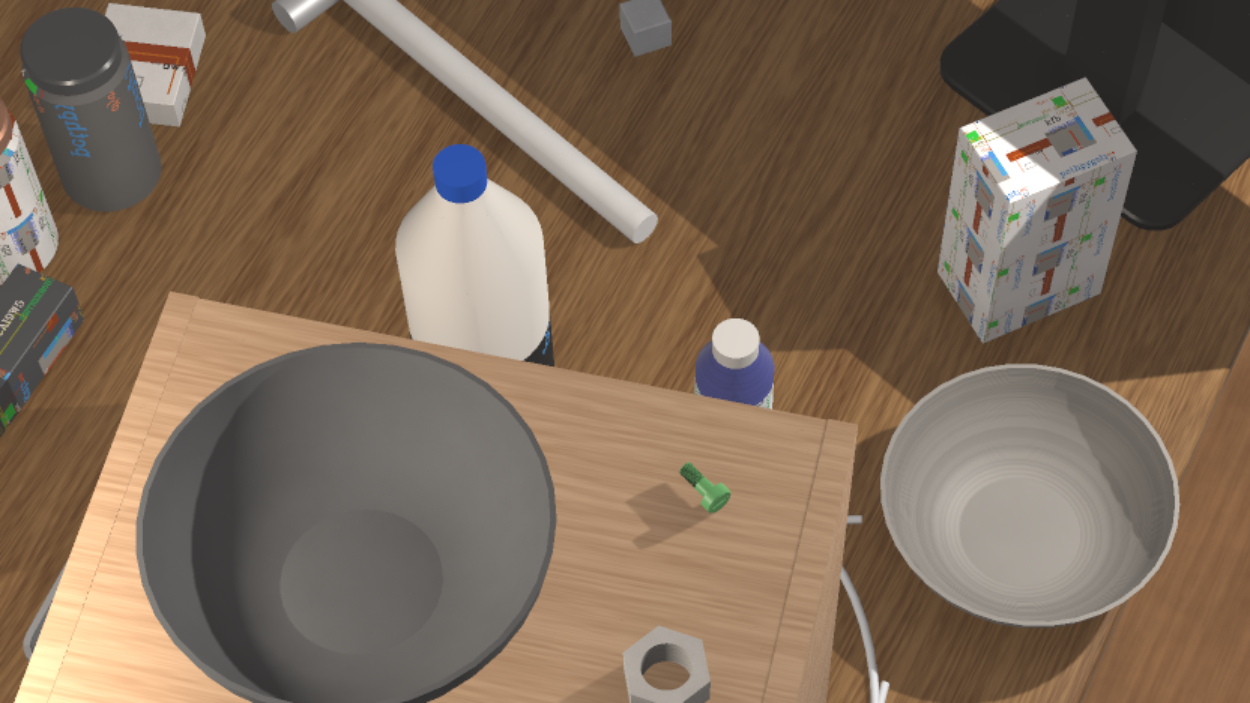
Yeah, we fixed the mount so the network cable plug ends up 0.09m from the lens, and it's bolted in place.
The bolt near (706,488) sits 1.29m from the camera.
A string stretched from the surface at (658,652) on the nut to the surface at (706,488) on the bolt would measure 0.09m.
